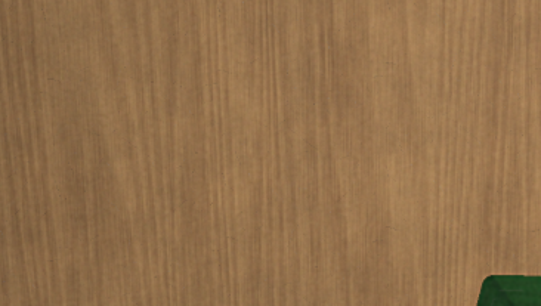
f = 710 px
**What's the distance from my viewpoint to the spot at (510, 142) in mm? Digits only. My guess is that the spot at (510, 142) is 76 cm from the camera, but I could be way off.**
875

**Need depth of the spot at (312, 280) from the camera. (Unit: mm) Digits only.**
843

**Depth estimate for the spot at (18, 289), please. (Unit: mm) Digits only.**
775

